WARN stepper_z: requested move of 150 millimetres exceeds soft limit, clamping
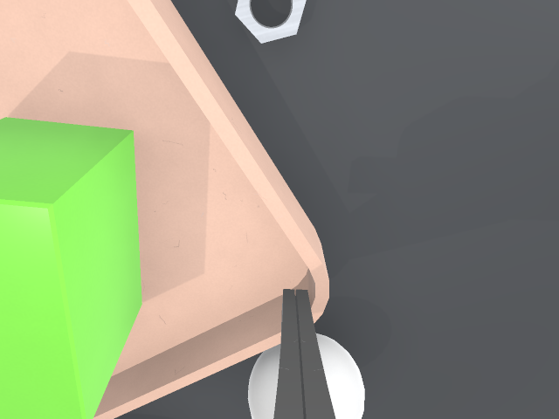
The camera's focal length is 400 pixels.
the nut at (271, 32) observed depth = 121 millimetres.
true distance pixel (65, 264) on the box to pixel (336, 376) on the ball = 107 millimetres.
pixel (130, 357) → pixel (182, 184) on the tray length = 96 millimetres.
